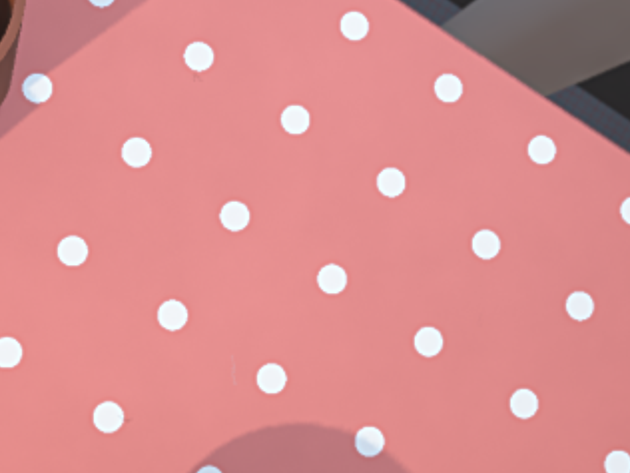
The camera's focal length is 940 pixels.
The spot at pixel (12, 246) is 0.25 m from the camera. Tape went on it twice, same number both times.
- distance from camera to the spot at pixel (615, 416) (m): 0.29
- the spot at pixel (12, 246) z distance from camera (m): 0.25
